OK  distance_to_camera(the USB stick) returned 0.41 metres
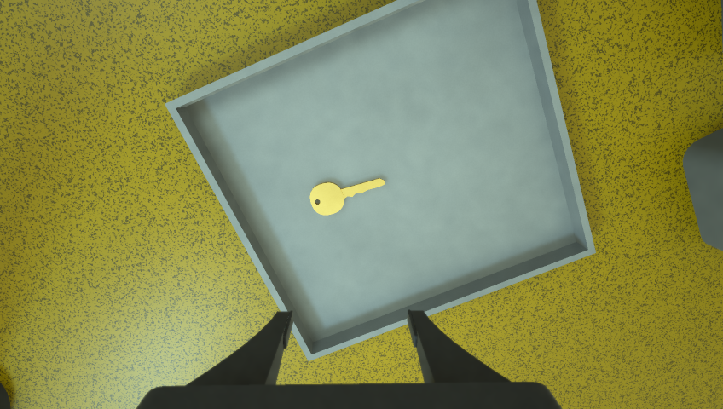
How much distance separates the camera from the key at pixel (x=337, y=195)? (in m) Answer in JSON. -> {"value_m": 0.28}
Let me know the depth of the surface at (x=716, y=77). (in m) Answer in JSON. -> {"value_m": 0.27}
